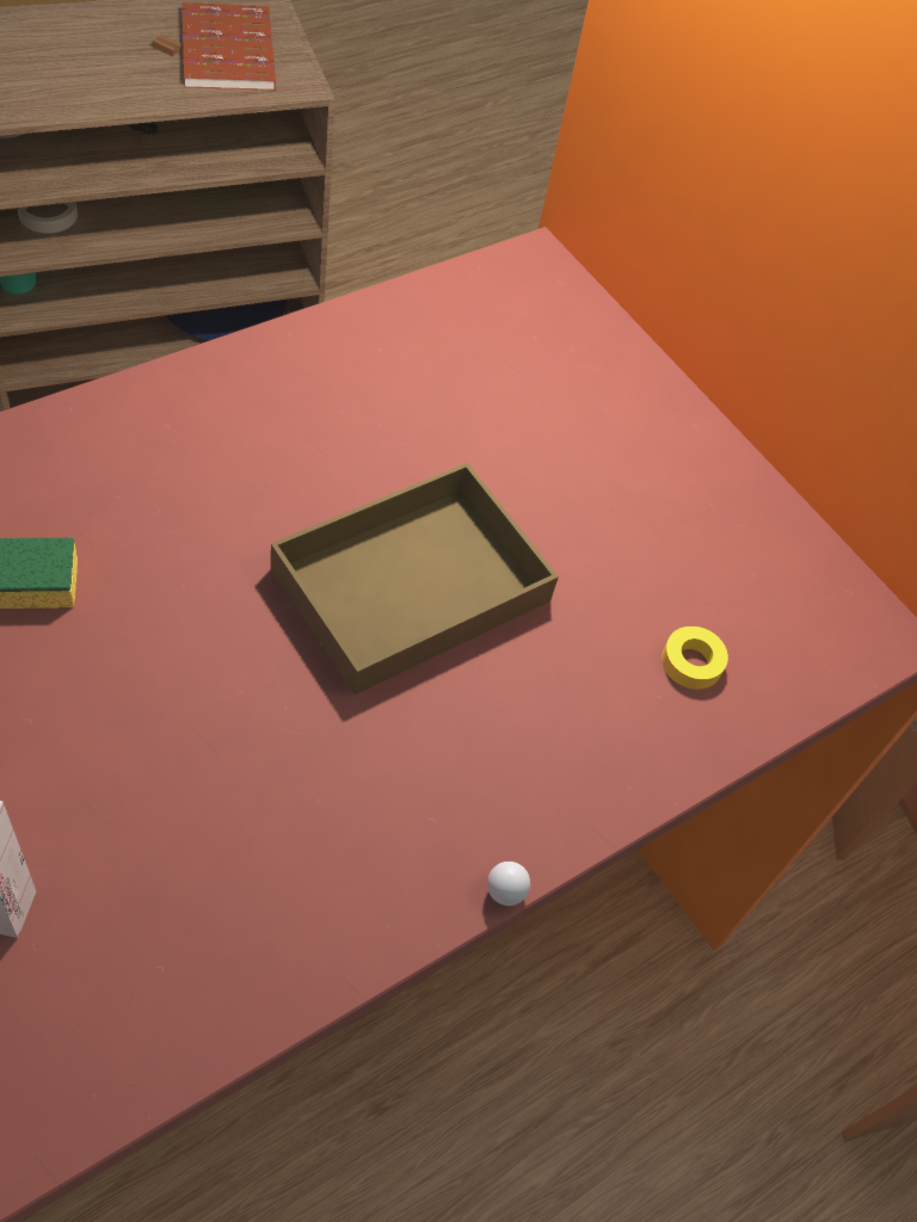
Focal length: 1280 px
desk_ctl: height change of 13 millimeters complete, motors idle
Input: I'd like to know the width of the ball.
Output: 35 millimeters
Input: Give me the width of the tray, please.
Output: 234 millimeters
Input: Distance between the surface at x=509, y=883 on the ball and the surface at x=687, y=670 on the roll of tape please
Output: 296 millimeters
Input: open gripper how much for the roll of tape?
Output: 59 millimeters
